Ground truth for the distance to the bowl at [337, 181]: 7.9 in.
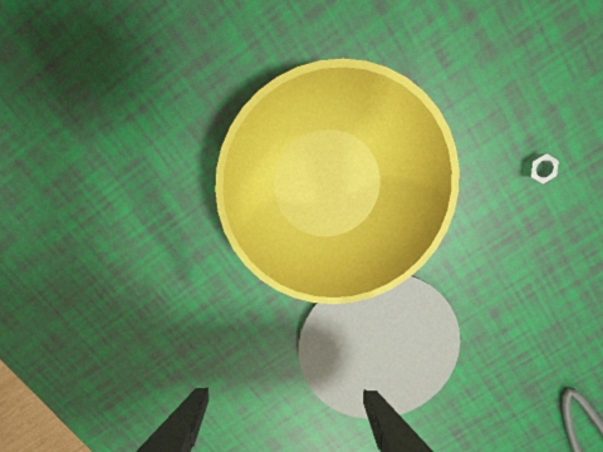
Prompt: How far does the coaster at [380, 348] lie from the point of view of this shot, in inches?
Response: about 8.9 in

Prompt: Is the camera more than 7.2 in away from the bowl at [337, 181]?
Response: yes

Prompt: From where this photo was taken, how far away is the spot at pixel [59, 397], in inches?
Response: about 8.6 in

